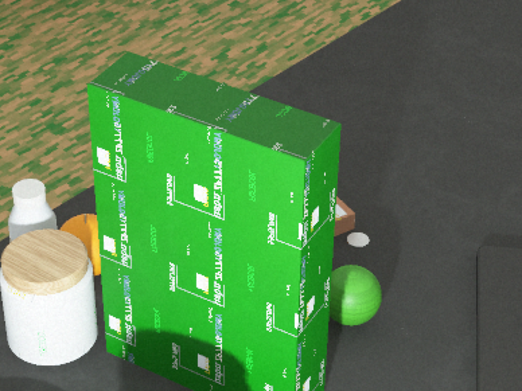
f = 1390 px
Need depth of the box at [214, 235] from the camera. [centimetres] 112.4 cm.
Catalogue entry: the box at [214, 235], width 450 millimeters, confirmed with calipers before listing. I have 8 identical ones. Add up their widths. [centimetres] 360 cm.
